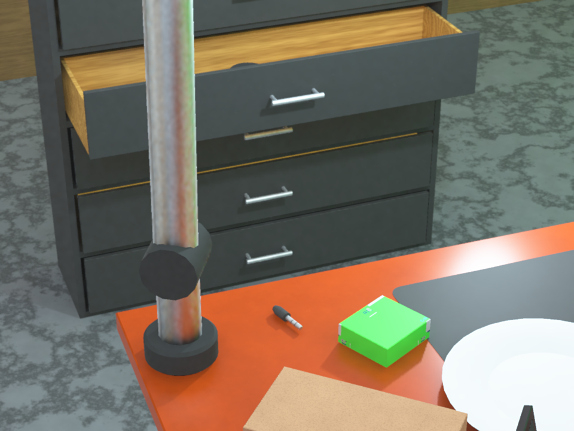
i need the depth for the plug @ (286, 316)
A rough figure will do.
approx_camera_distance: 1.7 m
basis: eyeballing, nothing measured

1.6 m.

